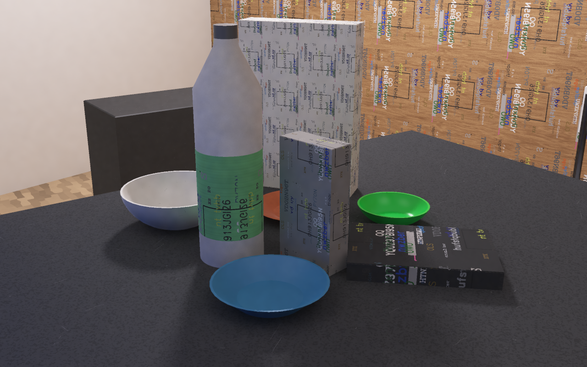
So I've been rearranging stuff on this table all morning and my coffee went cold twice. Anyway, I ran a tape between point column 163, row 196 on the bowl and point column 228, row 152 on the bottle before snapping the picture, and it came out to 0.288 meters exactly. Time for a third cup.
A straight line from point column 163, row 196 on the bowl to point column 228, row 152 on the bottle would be 0.288 meters long.
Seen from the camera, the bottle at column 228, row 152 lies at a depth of 0.805 meters.
